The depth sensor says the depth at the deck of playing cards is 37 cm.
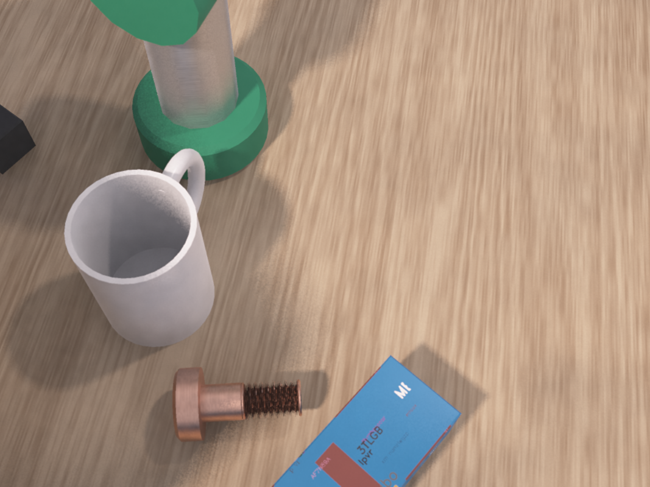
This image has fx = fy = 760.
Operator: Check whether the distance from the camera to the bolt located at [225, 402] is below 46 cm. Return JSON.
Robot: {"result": true}
